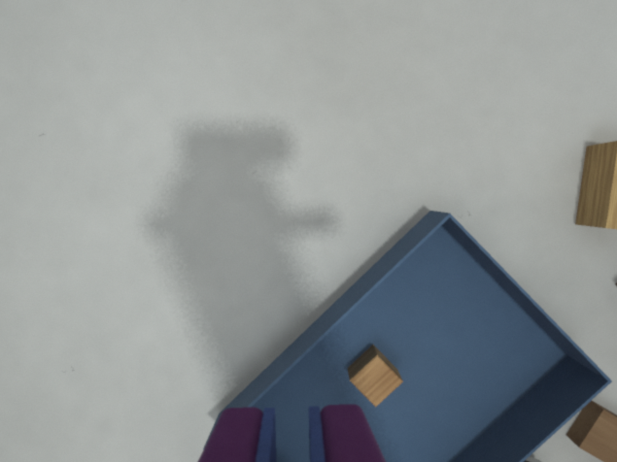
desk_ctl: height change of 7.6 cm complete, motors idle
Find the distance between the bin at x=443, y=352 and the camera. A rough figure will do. 40 cm.
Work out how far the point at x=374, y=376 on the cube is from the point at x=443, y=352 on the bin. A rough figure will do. 7 cm.
